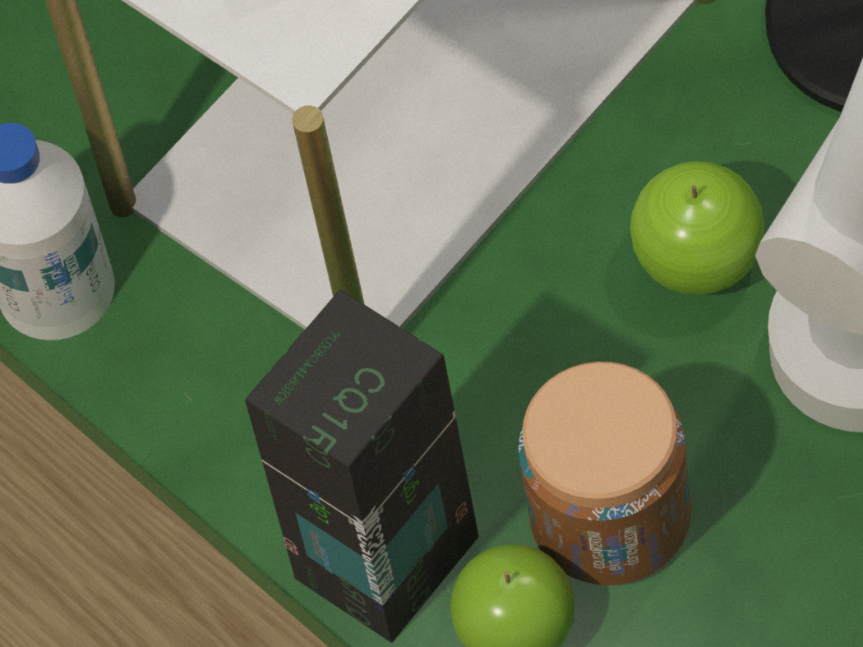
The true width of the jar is 0.08 m.
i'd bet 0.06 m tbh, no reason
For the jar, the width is 0.08 m.
